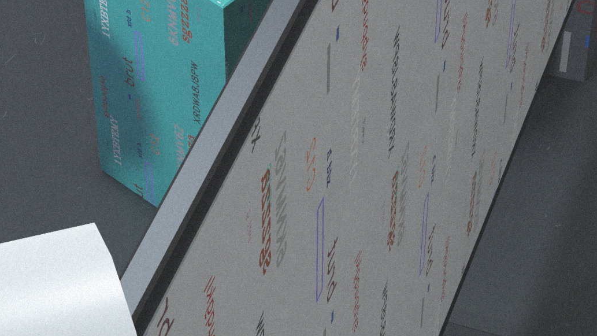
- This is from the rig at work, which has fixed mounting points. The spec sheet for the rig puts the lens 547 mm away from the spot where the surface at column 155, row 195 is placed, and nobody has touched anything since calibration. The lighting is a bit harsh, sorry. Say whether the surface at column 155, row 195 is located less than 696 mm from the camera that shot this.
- Yes
